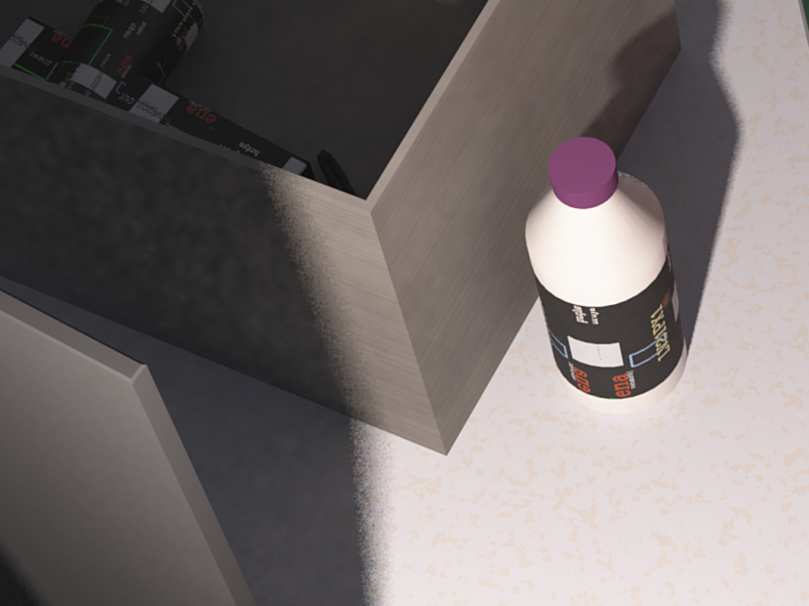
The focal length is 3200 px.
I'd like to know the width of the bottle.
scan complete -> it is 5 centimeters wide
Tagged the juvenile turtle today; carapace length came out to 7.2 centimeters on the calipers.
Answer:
5 centimeters
